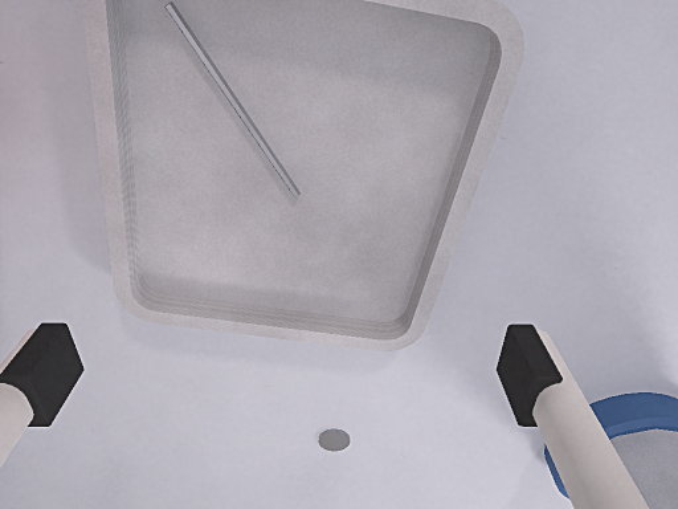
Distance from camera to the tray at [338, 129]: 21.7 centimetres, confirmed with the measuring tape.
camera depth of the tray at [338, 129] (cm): 21.7
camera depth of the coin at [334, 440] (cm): 34.7
